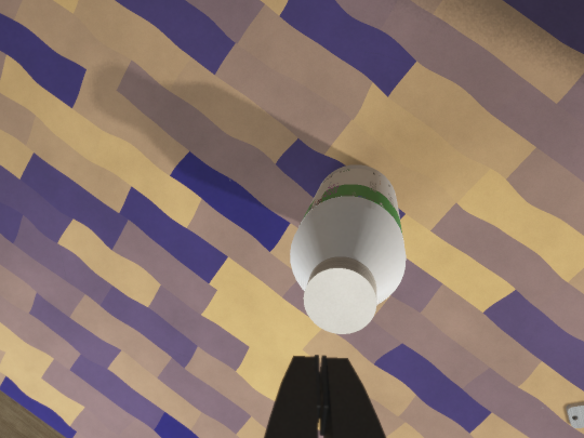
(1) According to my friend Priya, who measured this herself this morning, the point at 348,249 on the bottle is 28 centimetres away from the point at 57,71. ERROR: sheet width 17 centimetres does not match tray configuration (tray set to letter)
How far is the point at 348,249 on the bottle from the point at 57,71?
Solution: 28 centimetres
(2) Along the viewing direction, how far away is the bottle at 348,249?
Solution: 20.9 centimetres
